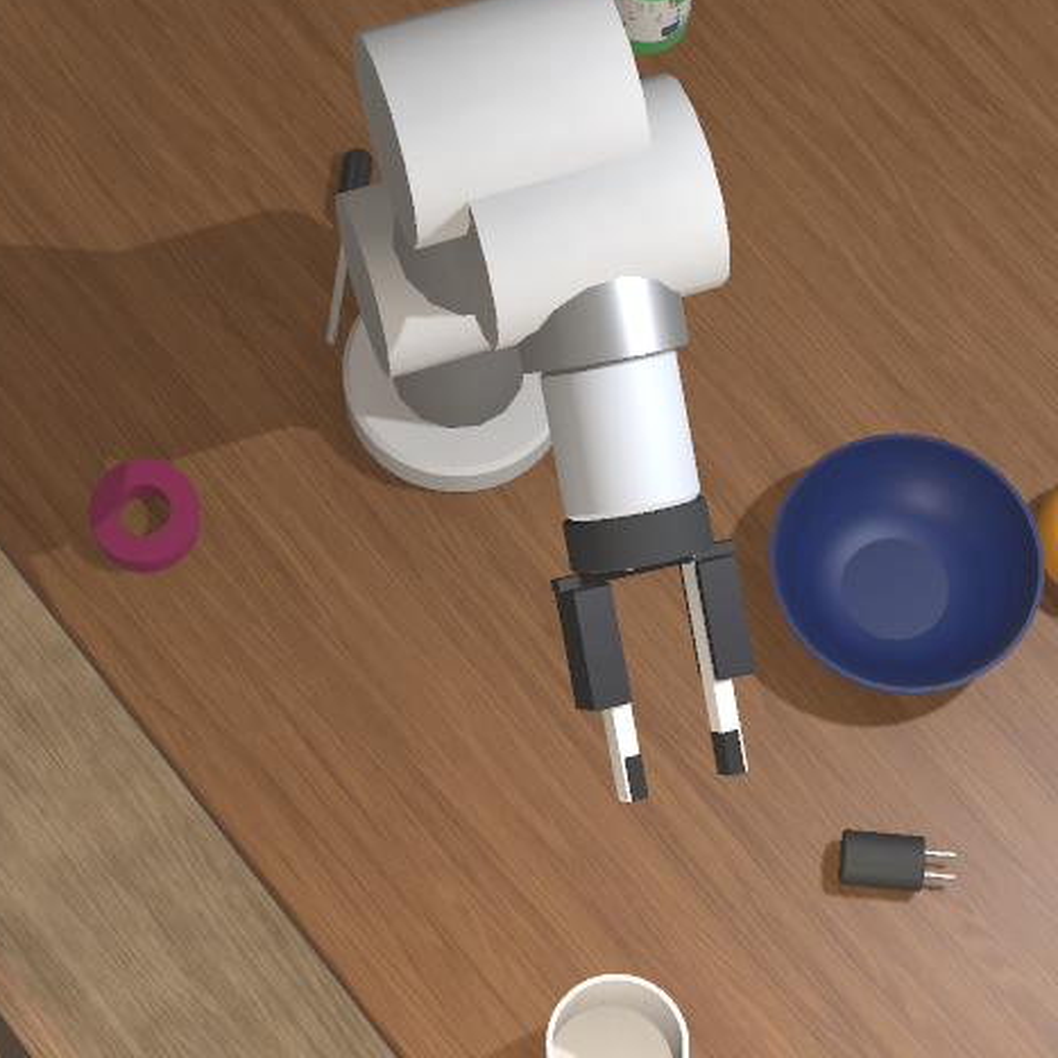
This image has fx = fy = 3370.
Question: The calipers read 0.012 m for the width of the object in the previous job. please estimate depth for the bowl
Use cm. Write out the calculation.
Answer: Physical size ≈ 15.5 cm
Opposite edges: (810, 467), (1002, 659)
Size in the image = √((1002 − 810)² + (659 − 467)²) = 272 px
Depth = focal length × physical size / size in the image = 3370 × 15.5 / 272 = 192.0 cm
